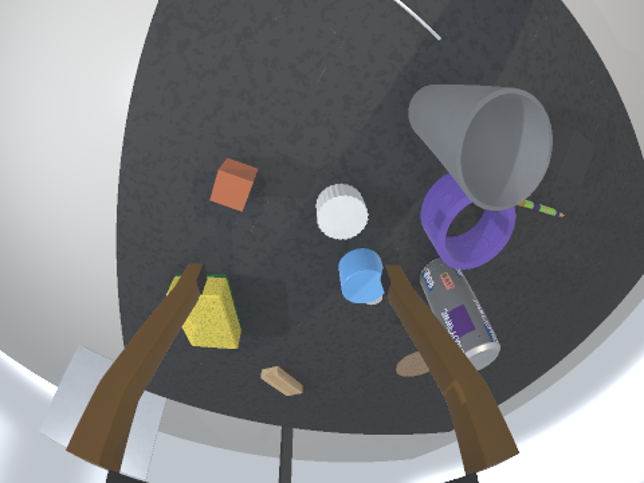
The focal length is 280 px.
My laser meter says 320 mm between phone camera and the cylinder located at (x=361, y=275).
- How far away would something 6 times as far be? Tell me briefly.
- It works out to 1920 mm.
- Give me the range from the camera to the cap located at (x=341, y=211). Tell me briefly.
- The camera sees the cap located at (x=341, y=211) at a depth of 285 mm.
